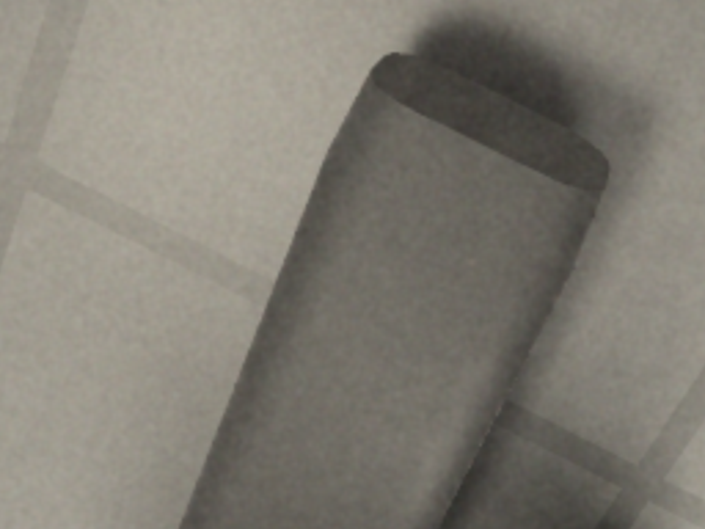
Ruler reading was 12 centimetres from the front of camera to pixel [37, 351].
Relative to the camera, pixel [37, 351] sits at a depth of 12 centimetres.
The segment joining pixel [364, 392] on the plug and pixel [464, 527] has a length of 2.7 centimetres.
